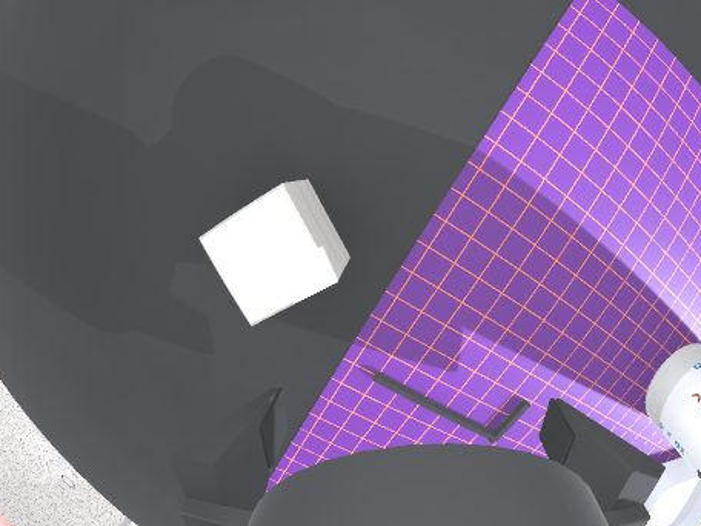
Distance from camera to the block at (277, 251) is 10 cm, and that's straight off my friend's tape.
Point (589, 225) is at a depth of 11.5 cm.
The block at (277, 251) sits 10 cm from the camera.
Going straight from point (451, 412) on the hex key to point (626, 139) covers 12.7 cm.
